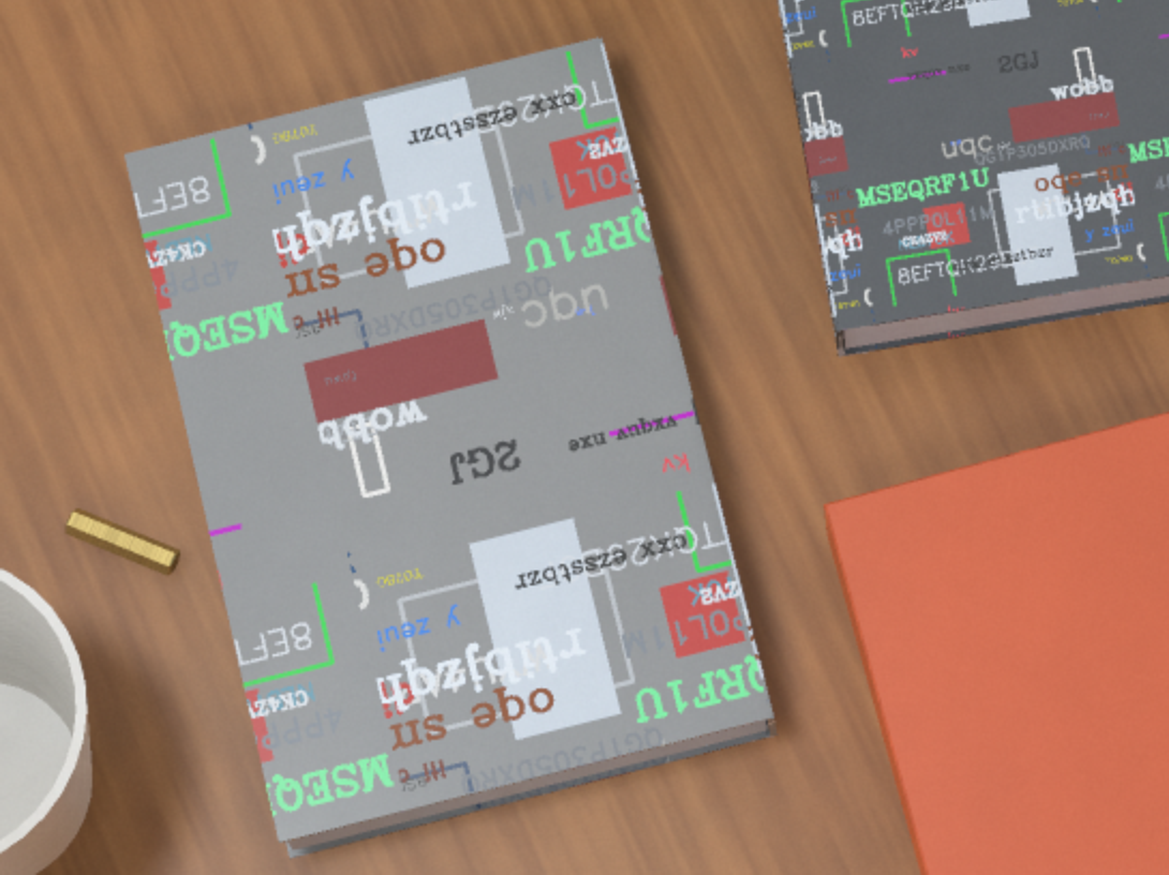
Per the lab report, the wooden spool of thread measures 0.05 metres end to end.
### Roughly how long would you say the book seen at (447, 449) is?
0.22 metres

